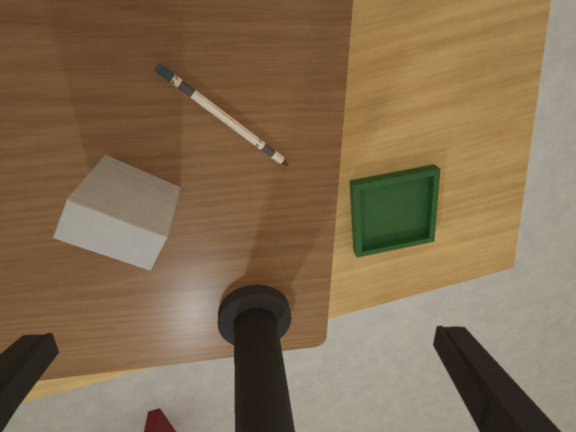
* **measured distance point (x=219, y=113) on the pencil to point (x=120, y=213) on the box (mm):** 122
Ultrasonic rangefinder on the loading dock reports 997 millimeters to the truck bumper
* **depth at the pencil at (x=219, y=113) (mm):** 320
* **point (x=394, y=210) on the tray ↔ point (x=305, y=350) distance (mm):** 1256
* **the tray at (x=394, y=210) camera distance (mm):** 405
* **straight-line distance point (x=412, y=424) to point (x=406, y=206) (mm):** 1979
